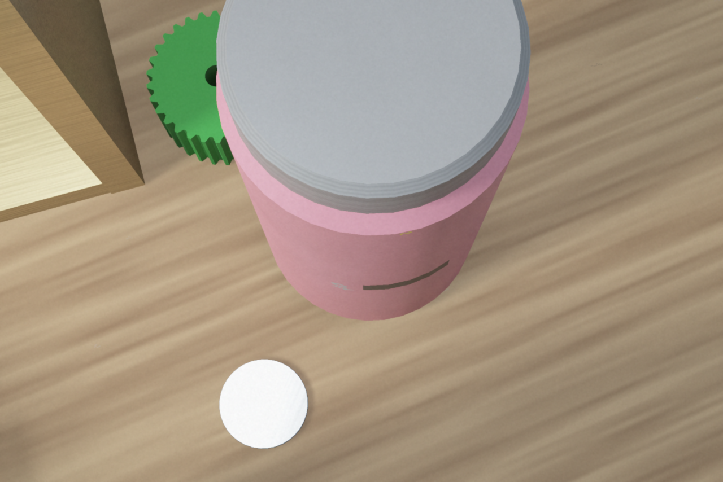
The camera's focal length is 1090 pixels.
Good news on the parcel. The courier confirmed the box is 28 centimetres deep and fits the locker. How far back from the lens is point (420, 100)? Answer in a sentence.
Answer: The distance from the camera to point (420, 100) is 19 centimetres.
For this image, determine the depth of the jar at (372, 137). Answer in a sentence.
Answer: The camera is separated from the jar at (372, 137) by 19 centimetres.
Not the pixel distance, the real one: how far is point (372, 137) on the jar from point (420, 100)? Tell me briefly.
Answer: Straight-line distance, point (372, 137) on the jar to point (420, 100): 1 centimetre.
